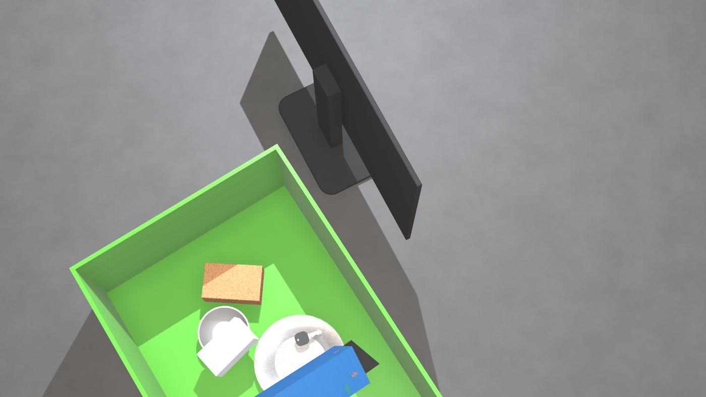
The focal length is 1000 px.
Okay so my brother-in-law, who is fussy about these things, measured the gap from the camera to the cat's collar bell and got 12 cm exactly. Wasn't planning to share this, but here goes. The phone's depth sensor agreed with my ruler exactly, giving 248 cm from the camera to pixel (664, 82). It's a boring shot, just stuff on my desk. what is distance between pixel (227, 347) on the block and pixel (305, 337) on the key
about 18 cm
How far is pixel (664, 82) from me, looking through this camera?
248 cm
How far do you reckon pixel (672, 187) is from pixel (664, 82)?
about 27 cm
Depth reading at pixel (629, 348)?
about 230 cm
